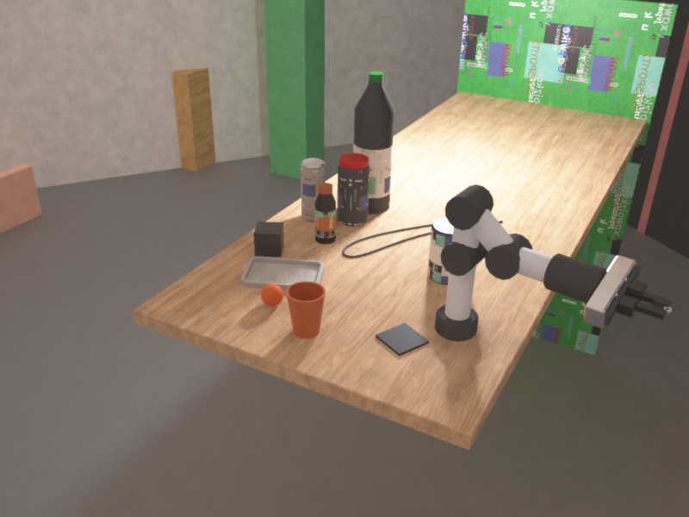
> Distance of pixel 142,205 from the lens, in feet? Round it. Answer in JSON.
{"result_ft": 12}
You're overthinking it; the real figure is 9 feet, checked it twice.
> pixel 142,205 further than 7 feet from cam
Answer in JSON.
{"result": true}
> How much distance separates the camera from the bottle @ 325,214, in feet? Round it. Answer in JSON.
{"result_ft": 3}
